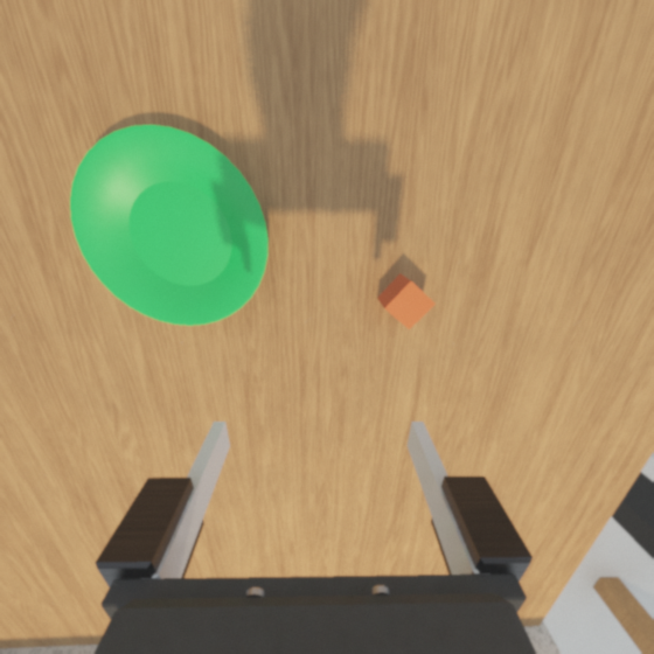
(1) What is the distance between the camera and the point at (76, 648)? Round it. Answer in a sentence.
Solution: Its depth is about 0.47 m.
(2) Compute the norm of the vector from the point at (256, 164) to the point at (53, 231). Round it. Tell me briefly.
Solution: About 0.17 m.
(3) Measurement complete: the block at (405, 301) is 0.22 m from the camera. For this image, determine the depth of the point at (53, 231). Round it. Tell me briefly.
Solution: 0.22 m.
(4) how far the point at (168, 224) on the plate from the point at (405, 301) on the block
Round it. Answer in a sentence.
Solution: I get 0.2 m.
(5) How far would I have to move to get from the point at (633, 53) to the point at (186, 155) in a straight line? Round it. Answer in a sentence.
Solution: It comes to 0.32 m.
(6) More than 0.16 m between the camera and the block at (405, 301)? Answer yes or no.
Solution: Yes.
